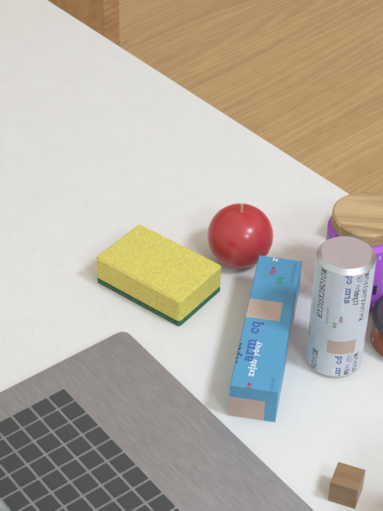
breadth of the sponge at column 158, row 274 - 3 inches.
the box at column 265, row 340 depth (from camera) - 48.1 inches.
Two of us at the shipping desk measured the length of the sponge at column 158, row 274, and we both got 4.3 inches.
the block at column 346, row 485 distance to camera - 42.1 inches.
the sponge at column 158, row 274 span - 4.3 inches.
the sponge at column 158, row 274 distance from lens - 49 inches.
